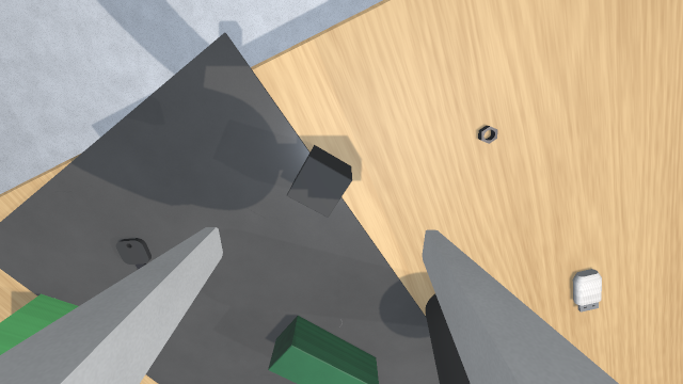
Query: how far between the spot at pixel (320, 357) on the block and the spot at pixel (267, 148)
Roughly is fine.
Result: Approximately 17cm
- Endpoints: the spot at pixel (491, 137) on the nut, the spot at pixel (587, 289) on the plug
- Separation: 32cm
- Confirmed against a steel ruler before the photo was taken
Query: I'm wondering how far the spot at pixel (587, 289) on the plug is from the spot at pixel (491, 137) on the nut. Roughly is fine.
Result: 32cm
